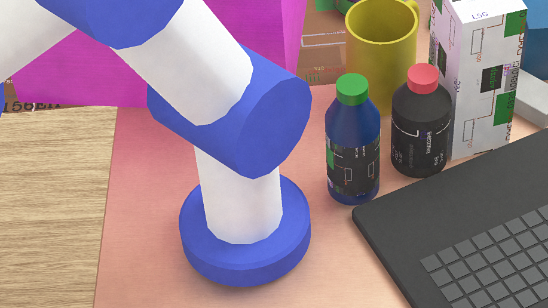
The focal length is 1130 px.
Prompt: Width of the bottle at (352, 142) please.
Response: about 51 mm

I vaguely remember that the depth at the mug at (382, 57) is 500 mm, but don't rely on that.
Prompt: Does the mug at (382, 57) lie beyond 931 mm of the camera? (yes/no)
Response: yes

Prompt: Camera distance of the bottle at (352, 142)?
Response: about 1068 mm

